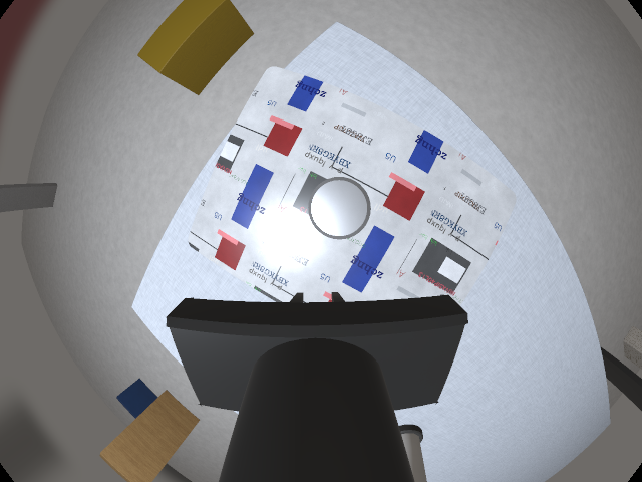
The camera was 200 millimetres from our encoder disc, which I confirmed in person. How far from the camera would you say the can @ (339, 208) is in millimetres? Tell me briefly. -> Approximately 247 millimetres.
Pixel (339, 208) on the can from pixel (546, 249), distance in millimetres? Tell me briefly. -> 413 millimetres
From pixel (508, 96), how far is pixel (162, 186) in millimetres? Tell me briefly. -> Somewhere around 2150 millimetres.
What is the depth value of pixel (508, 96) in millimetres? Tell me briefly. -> Maybe 904 millimetres.
